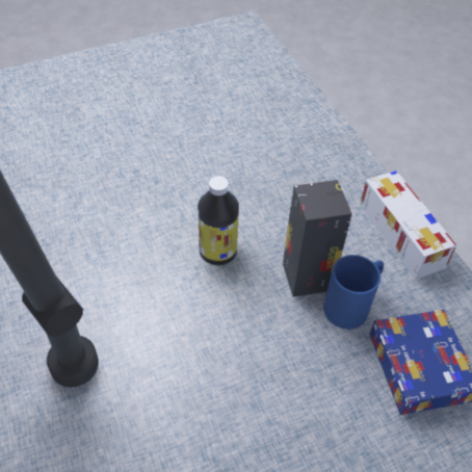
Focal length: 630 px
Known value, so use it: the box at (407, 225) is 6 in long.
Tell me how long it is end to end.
6 in
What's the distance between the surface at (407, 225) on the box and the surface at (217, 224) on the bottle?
approx. 9.8 in
